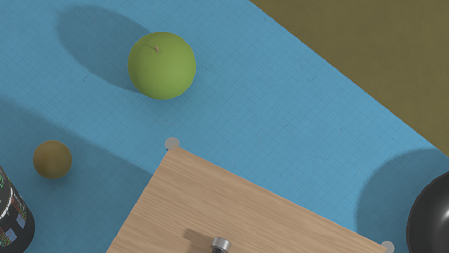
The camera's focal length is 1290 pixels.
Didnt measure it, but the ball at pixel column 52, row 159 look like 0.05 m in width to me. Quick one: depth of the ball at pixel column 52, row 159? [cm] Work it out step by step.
Real span ≈ 4.2 cm
Endpoints: (32, 159), (72, 159)
Span in the image = 72 − 32 = 40 px
Depth = focal length × real span / span in the image = 1290 × 4.2 / 40 = 135.4 cm
